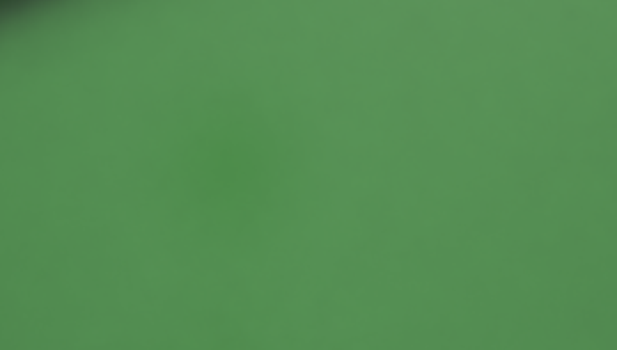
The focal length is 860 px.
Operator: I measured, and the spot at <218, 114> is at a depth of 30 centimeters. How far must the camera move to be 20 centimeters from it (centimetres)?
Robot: Going by the figure you gave, it's 10 centimeters.
